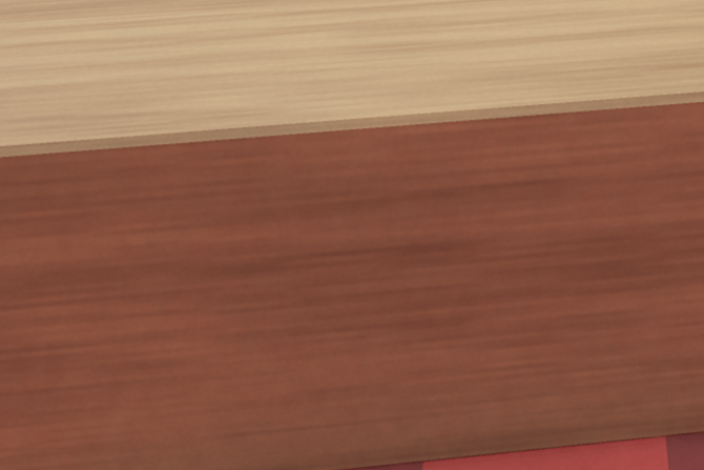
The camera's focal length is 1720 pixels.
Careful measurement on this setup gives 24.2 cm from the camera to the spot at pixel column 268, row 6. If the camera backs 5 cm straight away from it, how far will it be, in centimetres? 29.2
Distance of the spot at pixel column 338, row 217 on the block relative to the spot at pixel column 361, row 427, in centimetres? 3.2
